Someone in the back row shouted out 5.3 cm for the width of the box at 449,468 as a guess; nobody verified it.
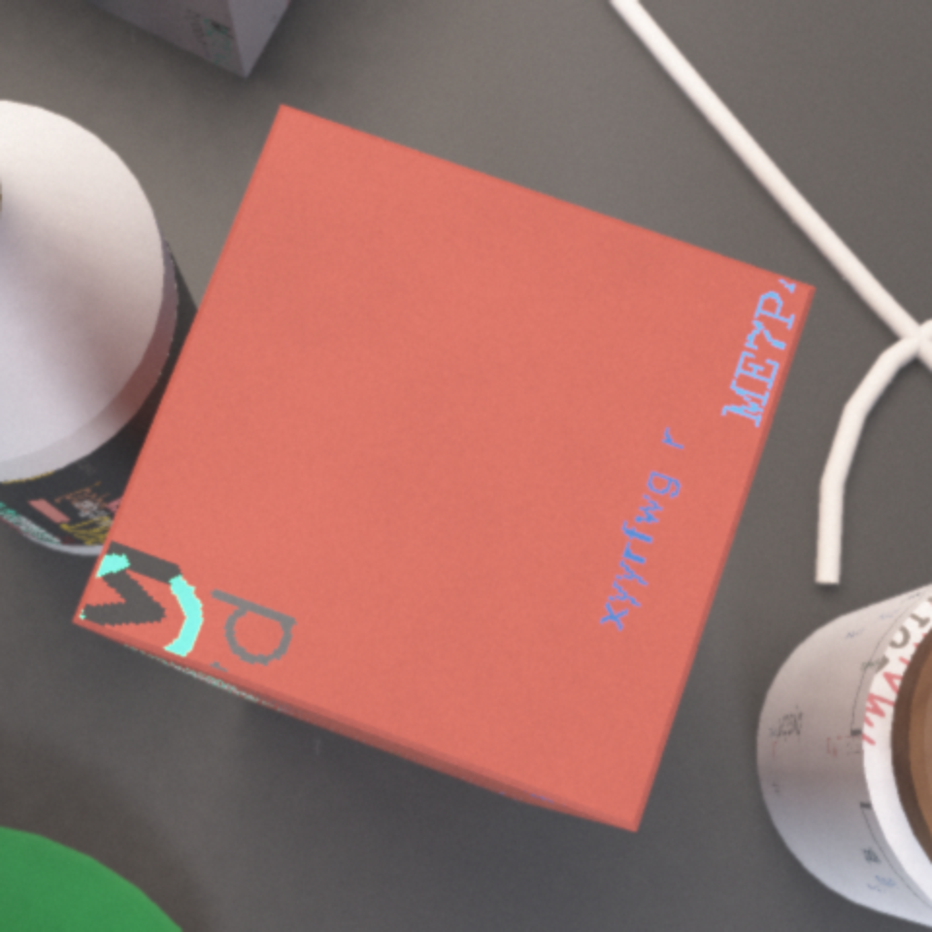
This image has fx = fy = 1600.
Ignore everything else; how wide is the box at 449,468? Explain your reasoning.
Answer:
Distance ≈ 19.7 cm
Opposite edges: (174, 375), (723, 563)
Size in the image = √((723 − 174)² + (563 − 375)²) = 580 px
Physical size = distance × size in the image ÷ focal length = 19.7 × 580 ÷ 1600 = 7.1 cm
